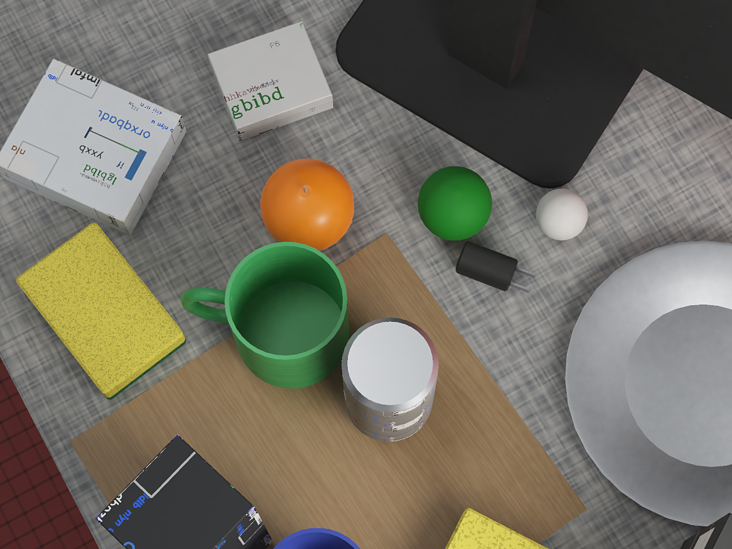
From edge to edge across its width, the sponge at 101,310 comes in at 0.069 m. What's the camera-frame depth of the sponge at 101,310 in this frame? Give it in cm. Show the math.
Physical size ~ 6.9 cm (your figure)
Edges: (62, 340), (141, 279)
Size in pixels = sqrt((141 - 62)**2 + (340 - 279)**2) = 100 px
Focal length ~ 1590 px
Distance = focal length * physical size / size in pixels = 1590 * 6.9 / 100 = 109.7 cm
